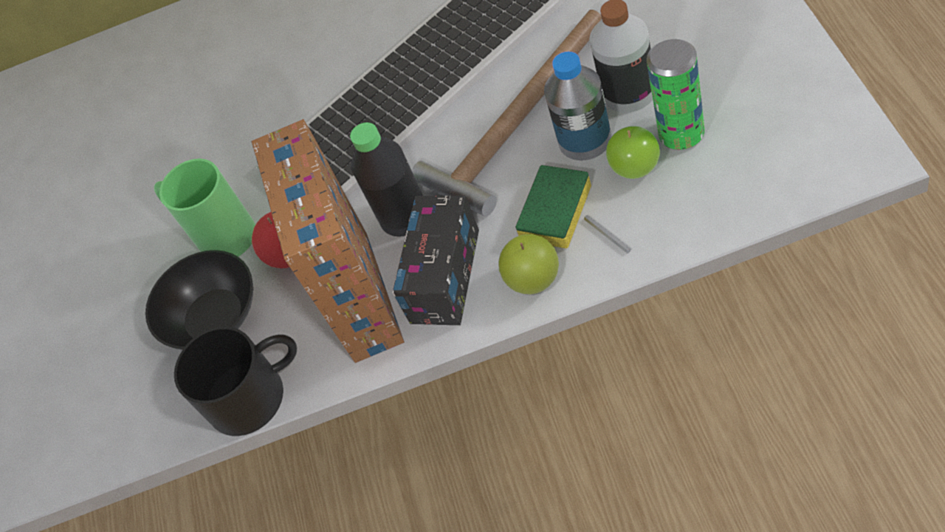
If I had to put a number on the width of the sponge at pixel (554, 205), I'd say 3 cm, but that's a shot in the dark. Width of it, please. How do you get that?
Depth ~ 127.6 cm
Endpoints: (528, 194), (580, 214)
Span in the image = sqrt((580 - 528)**2 + (214 - 194)**2) = 56 px
Focal length ~ 1130 px
Actual span = depth * span in the image / focal length = 127.6 * 56 / 1130 = 6.3 cm
